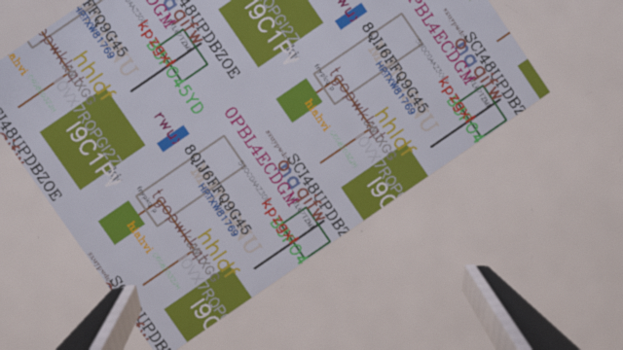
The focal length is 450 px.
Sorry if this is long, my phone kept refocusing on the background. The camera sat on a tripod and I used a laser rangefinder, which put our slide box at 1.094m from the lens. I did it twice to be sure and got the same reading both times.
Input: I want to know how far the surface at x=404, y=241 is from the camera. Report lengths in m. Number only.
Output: 0.28
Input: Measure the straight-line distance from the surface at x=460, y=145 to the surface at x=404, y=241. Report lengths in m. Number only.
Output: 0.07
